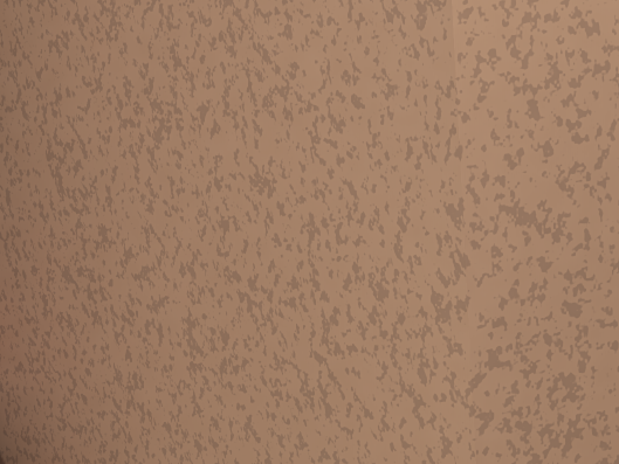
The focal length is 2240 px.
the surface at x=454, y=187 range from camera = 0.311 metres
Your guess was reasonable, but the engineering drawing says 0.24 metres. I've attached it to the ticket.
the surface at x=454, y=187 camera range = 0.24 metres
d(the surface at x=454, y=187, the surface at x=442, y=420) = 0.027 metres
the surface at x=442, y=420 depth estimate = 0.249 metres
